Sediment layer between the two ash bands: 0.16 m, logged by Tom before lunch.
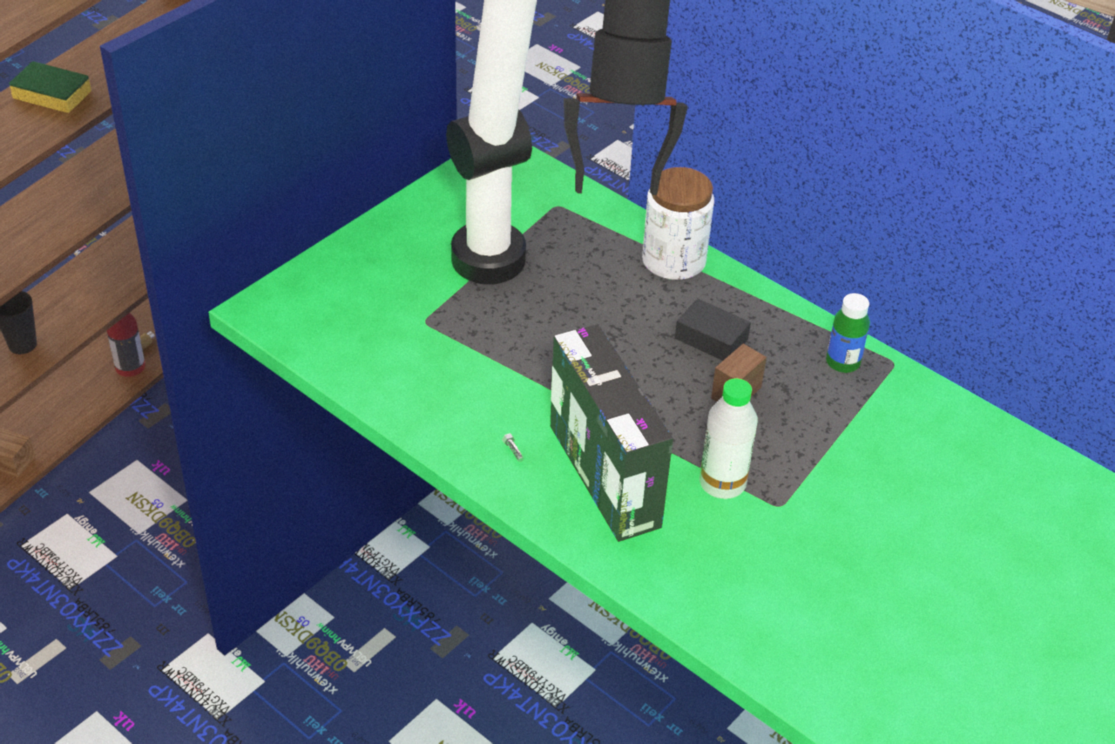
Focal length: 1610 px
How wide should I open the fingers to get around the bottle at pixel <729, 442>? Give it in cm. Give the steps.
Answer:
Distance: about 176.2 cm
Opposite edges: (706, 434), (752, 442)
Size in the image = sqrt((752 - 706)^2 + (442 - 434)^2) = 47 px
Physical size = distance * size in the image / focal length = 176.2 * 47 / 1610 = 5.1 cm
